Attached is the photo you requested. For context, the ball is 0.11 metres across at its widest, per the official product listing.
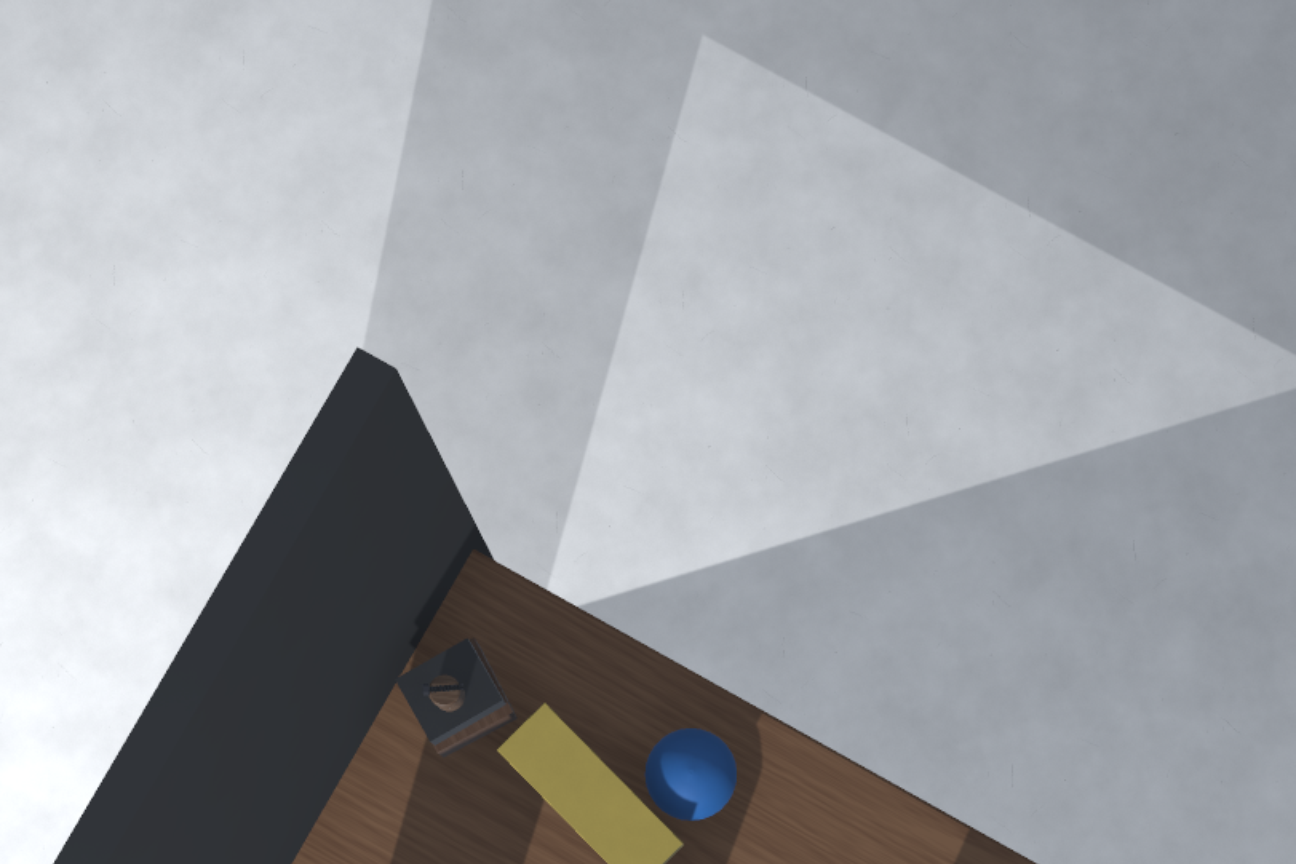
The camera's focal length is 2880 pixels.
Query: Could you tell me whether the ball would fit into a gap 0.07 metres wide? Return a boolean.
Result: False
